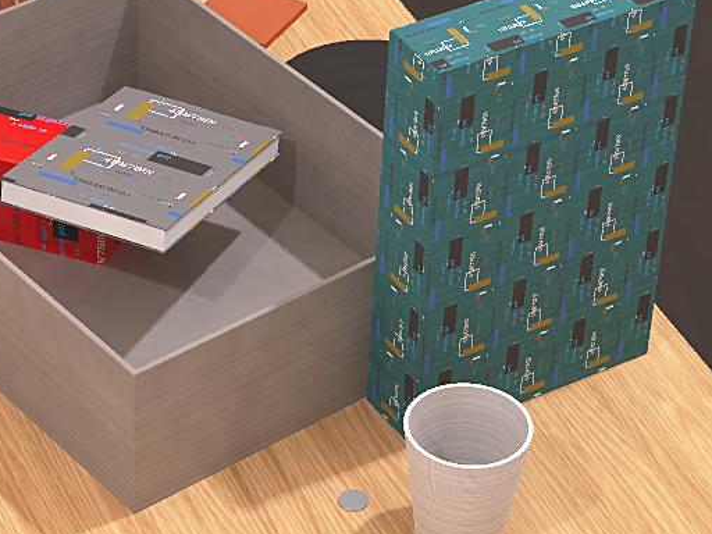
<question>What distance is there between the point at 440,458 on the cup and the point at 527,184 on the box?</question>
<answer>~0.6 feet</answer>
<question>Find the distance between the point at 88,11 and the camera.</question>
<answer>~7.4 feet</answer>
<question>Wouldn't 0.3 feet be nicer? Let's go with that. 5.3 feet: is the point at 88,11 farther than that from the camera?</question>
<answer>yep</answer>
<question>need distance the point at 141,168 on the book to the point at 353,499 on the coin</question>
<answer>~0.9 feet</answer>
